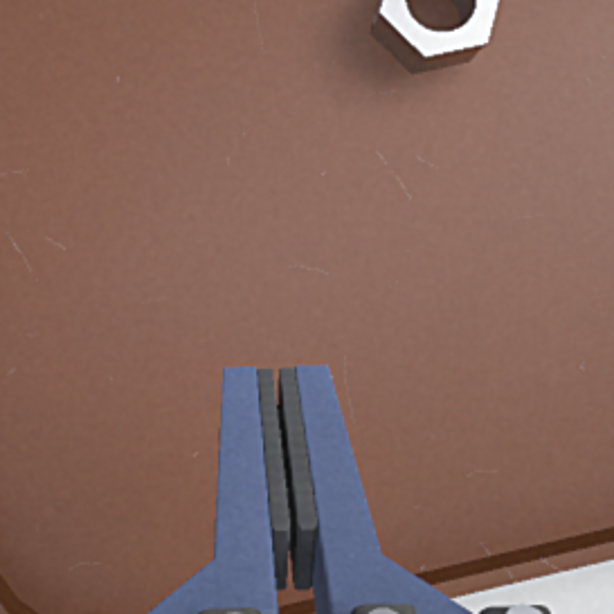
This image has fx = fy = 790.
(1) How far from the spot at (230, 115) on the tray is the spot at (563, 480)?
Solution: About 114 millimeters
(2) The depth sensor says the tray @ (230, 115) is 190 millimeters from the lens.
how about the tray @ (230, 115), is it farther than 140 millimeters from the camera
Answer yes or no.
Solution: Yes
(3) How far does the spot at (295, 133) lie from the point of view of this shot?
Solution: About 192 millimeters
